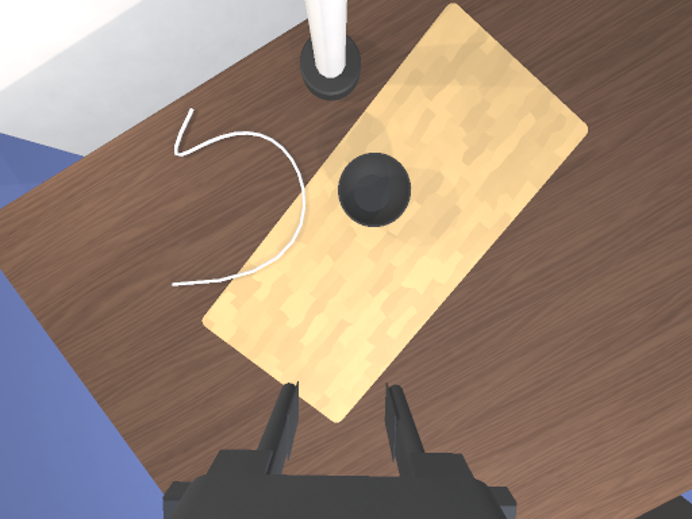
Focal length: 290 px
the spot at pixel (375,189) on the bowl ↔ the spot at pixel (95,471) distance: 1.693 m
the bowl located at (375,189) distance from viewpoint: 0.457 m
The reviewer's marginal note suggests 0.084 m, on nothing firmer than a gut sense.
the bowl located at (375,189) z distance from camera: 0.457 m
